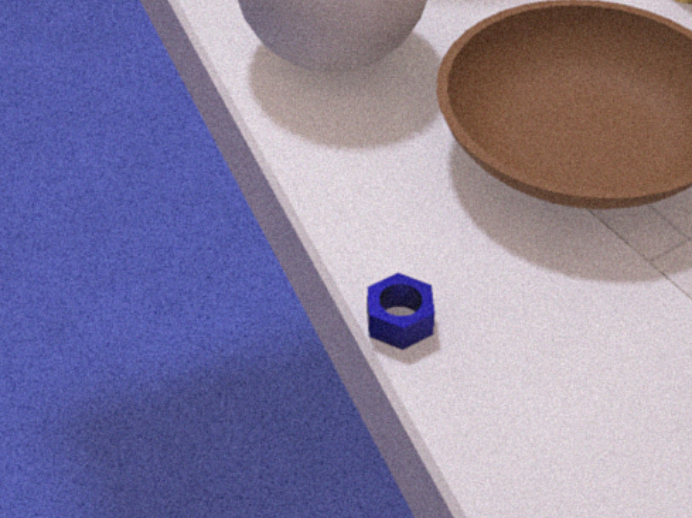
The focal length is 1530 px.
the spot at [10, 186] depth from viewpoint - 1349 mm
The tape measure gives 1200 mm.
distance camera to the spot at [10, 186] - 1200 mm
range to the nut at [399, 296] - 341 mm
